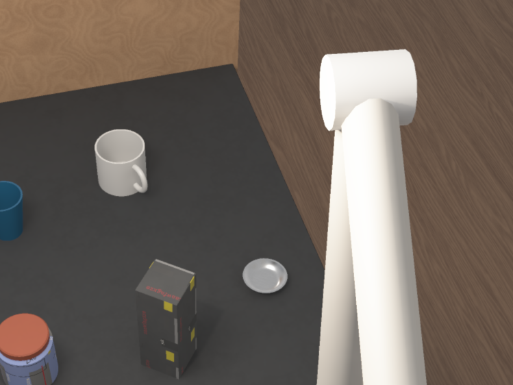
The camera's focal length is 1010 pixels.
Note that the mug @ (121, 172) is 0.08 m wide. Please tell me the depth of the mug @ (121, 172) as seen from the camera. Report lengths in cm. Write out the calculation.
True span ≈ 8.0 cm (given)
Opposite edges: (97, 164), (145, 161)
Apparent span = √((145 − 97)² + (164 − 161)²) = 48 px
Depth = focal length × true span ÷ apparent span = 1010 × 8.0 ÷ 48 = 168.3 cm
